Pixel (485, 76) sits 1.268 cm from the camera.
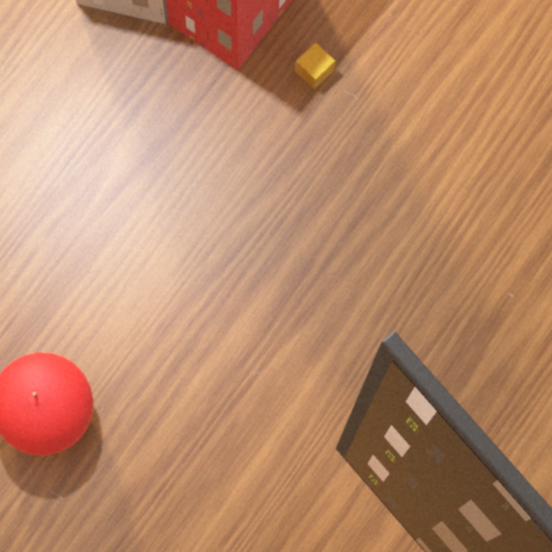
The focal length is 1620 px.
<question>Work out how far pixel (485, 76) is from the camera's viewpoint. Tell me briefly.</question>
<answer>About 1.268 m, going by the photo. Is 1.268 cm a typo?</answer>
